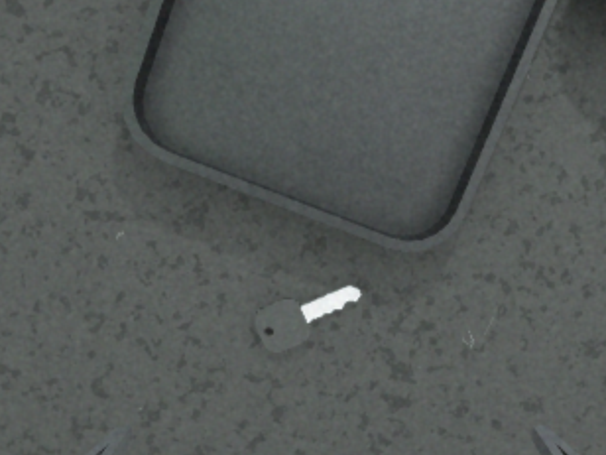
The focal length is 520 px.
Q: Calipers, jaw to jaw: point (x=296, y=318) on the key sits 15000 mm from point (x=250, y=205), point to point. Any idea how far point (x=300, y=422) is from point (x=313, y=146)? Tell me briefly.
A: approx 126 mm
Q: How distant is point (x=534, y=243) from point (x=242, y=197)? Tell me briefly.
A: Straight line: 131 mm.
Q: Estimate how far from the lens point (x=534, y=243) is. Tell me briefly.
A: Point (x=534, y=243) sits about 229 mm away.
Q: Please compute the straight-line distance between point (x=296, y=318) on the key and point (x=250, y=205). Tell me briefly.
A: 15000 mm can't be right. It looks like about 53 mm.
